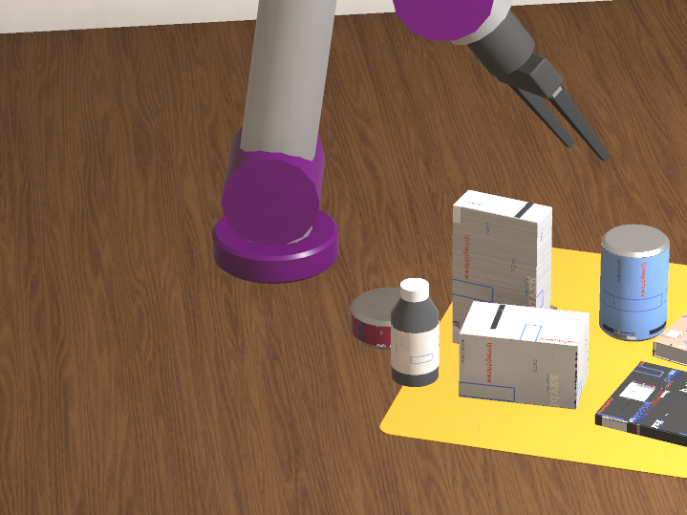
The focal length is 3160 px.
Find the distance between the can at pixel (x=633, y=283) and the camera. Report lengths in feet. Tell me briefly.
About 11.1 ft from the camera.
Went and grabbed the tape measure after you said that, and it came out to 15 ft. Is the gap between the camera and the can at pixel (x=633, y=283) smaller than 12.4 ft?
no
